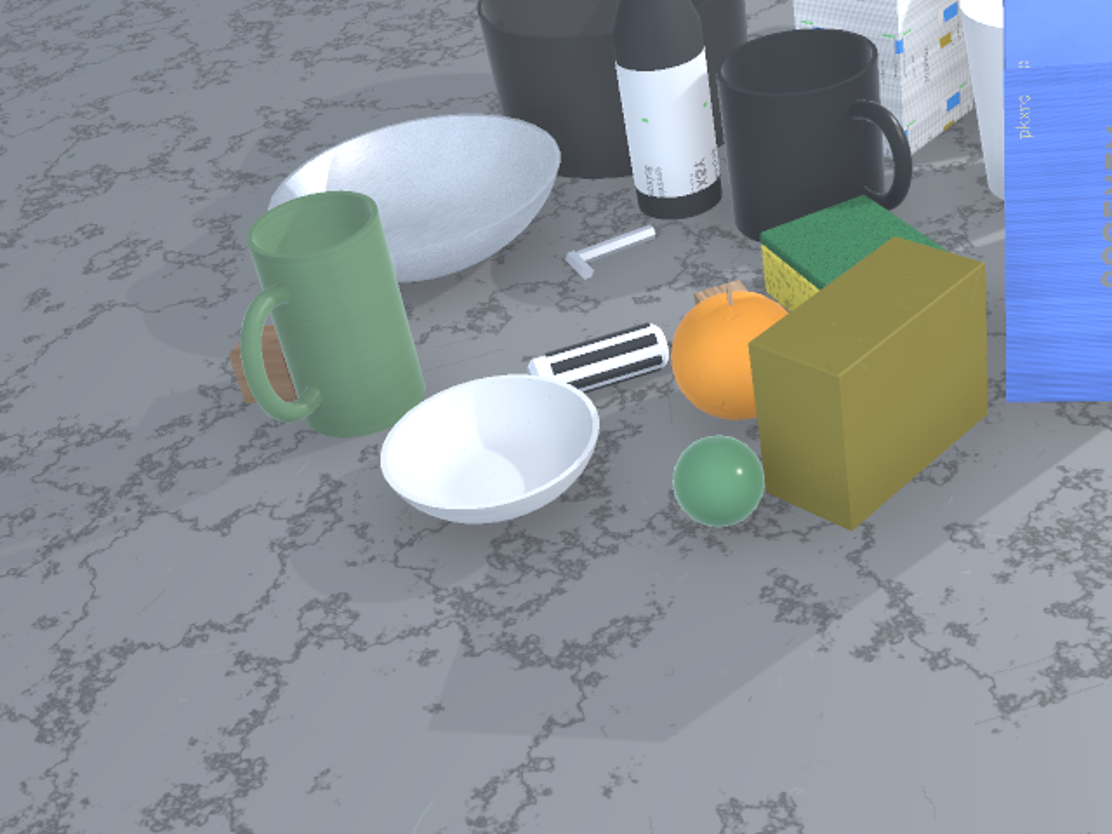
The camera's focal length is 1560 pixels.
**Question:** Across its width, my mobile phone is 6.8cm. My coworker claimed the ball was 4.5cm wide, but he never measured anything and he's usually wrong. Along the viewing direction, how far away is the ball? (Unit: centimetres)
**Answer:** About 65.9cm.

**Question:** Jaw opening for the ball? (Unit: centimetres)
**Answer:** About 3.9cm.

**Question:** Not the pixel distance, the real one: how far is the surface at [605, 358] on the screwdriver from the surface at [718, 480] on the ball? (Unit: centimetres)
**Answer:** About 13.5cm.

